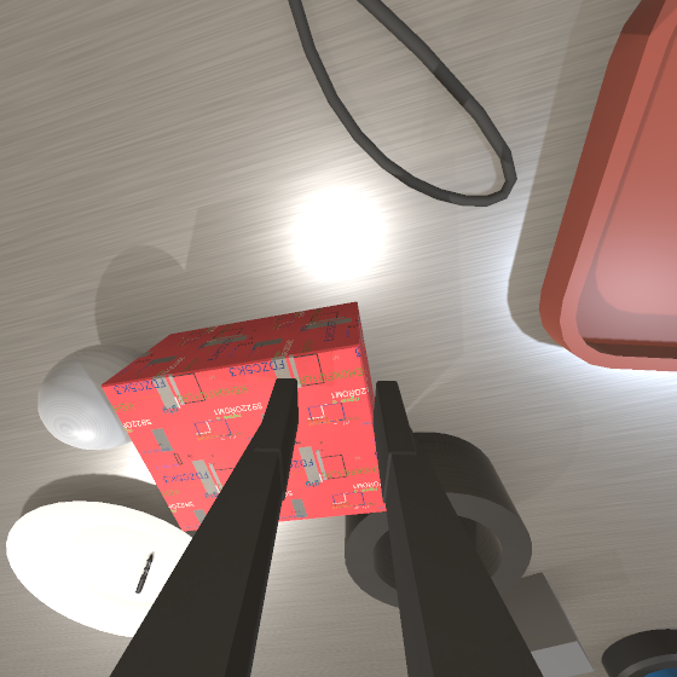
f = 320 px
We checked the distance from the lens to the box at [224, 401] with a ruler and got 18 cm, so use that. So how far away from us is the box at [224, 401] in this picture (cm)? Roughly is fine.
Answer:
18
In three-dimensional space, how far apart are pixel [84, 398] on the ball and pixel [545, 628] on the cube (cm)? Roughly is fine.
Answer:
45
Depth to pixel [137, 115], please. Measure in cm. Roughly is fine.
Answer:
19
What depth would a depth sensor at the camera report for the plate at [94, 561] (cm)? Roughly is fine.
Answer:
36
